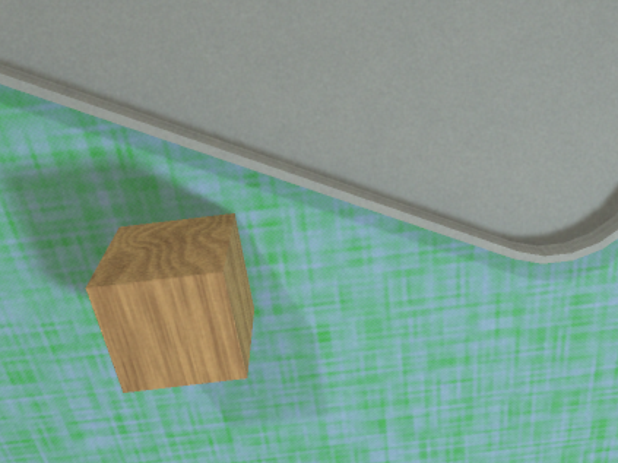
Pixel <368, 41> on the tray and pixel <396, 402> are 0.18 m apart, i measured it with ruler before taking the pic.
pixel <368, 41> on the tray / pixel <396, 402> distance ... 0.18 m.
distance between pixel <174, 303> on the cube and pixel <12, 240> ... 0.09 m.
